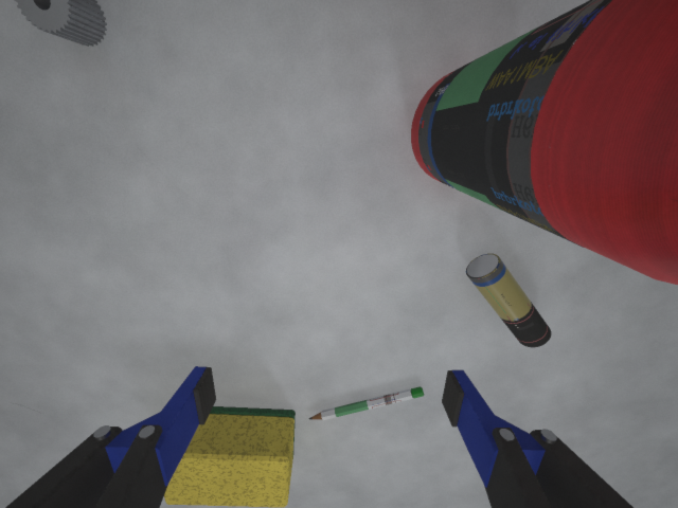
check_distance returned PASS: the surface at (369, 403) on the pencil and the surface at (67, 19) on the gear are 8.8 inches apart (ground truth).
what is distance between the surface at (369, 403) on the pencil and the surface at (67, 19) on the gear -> 8.8 inches
